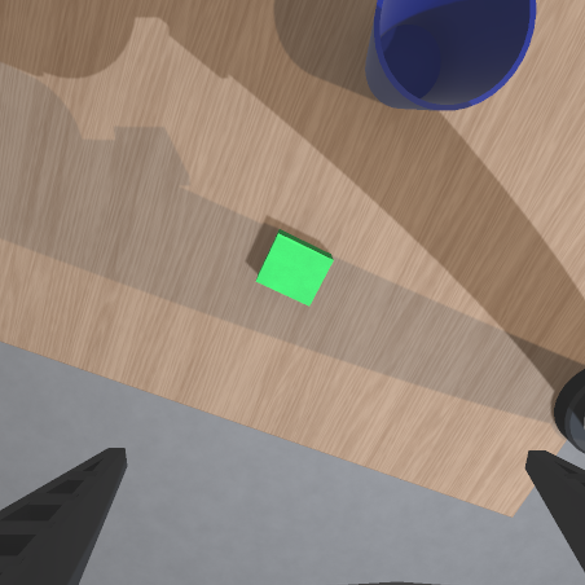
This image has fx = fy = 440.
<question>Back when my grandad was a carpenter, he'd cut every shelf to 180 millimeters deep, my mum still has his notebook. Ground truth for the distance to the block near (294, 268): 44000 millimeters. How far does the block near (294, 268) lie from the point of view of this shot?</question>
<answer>44000 millimeters can't be right. It looks like about 343 millimeters.</answer>
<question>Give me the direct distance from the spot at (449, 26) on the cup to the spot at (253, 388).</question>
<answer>315 millimeters.</answer>
